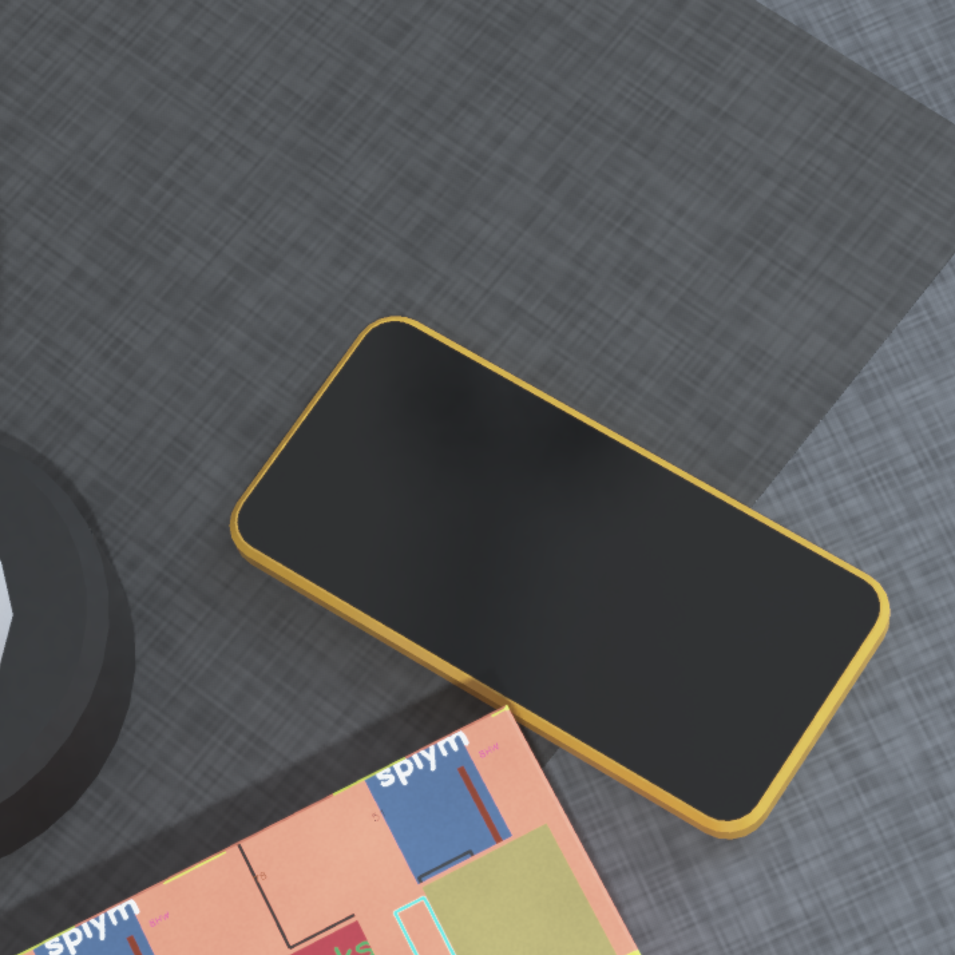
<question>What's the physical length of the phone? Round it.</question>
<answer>14 cm.</answer>
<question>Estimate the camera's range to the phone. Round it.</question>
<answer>77 cm.</answer>
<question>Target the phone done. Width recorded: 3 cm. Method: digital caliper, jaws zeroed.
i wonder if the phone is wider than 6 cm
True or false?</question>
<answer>False.</answer>
